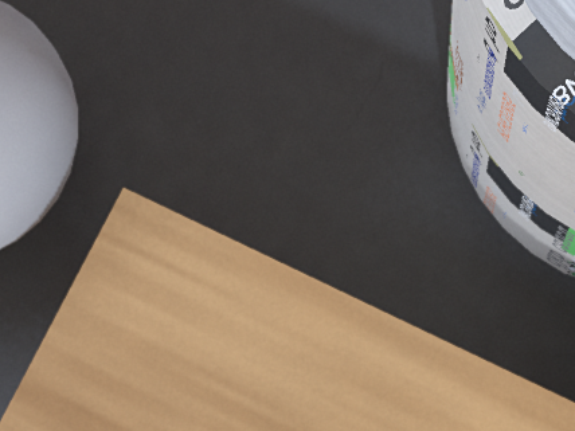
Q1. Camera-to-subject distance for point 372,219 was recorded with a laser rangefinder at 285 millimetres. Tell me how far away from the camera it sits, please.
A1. It's 285 millimetres away.

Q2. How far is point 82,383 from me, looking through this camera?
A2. 249 millimetres.

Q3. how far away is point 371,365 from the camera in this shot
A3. Depth: 246 millimetres.

